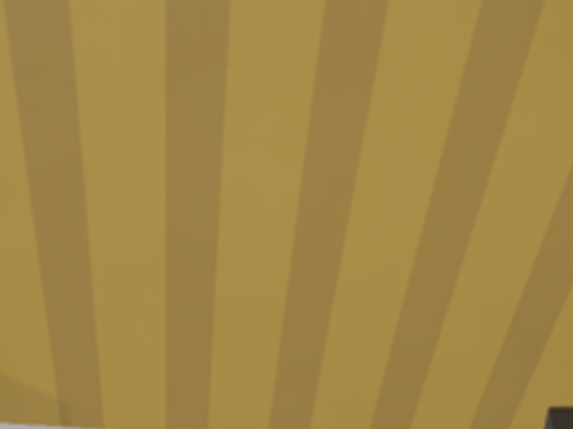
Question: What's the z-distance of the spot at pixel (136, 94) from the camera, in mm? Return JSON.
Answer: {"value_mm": 154}

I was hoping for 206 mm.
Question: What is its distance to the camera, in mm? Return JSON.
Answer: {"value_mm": 154}

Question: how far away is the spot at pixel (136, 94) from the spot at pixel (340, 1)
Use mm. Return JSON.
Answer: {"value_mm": 44}

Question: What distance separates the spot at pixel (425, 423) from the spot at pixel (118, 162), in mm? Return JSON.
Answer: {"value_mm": 114}

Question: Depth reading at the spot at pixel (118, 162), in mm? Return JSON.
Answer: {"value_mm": 164}

